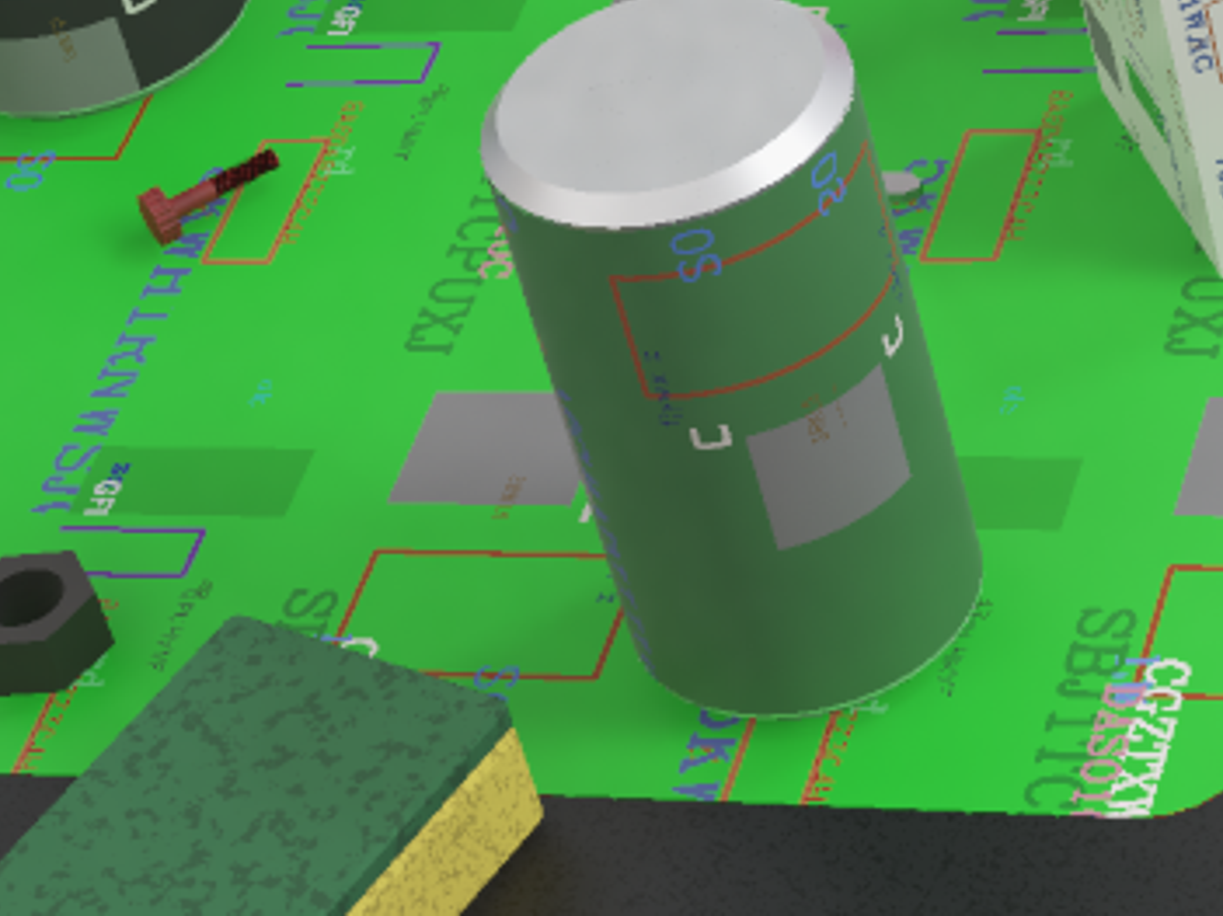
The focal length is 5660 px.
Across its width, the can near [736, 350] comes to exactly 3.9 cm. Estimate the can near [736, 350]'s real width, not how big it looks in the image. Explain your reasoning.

Real span = 3.9 cm (given)
Answer: 3.9 cm
